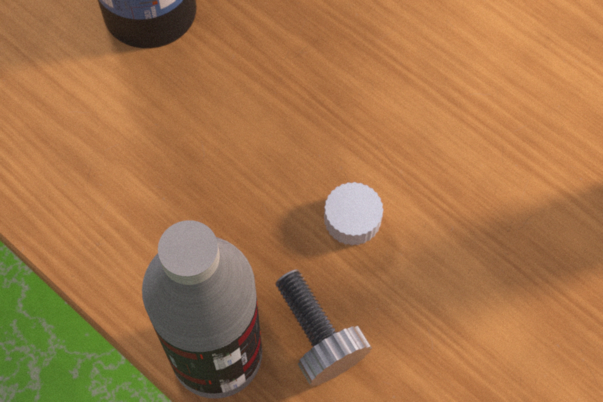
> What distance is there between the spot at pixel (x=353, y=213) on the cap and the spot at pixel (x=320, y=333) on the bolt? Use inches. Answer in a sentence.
My estimate is 3.8 inches.
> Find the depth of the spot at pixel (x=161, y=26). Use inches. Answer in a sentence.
Its depth is about 29 inches.
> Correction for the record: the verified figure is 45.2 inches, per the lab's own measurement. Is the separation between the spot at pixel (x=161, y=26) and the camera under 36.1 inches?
No.
